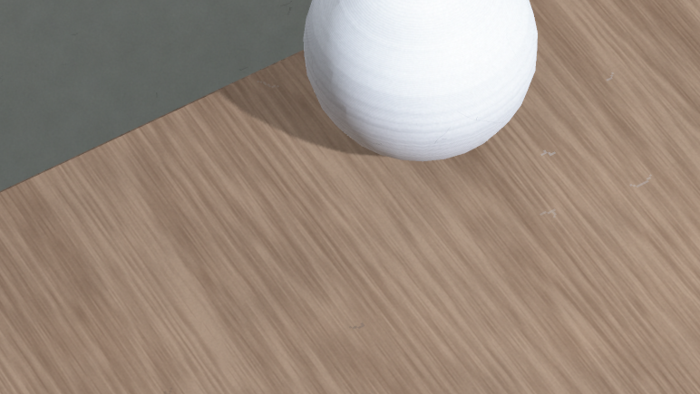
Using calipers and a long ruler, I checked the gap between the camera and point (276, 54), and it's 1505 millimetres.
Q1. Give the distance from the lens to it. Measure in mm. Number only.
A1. 1505

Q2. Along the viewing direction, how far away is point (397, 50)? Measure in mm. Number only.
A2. 889

